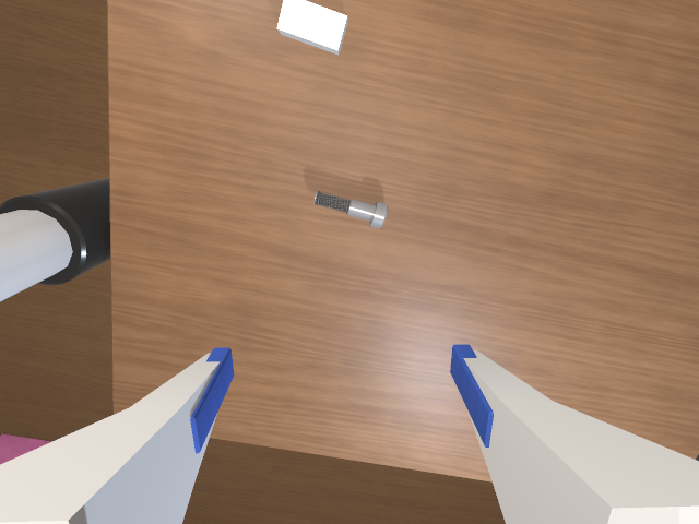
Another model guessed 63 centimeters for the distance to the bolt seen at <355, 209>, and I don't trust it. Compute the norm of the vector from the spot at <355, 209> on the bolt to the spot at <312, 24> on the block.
15.2 centimeters
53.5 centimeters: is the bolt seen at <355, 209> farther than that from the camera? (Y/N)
N
